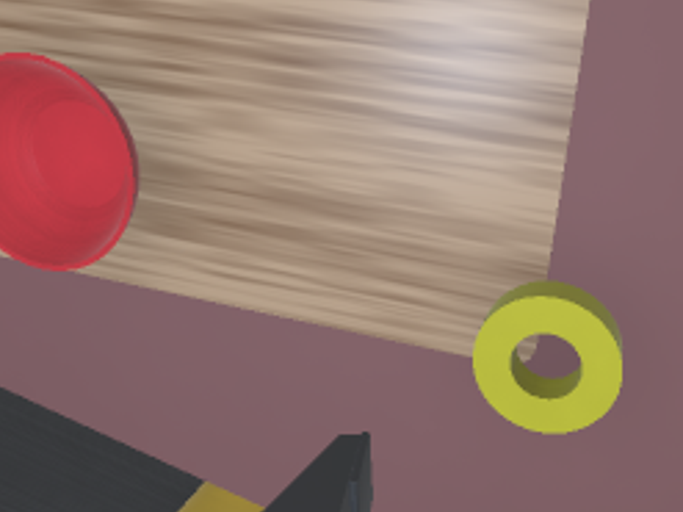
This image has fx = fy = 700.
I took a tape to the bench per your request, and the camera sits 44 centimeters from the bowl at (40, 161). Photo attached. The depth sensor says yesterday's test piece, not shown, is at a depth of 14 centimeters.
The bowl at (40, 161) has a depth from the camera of 44 centimeters.
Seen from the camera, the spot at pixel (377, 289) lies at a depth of 39 centimeters.
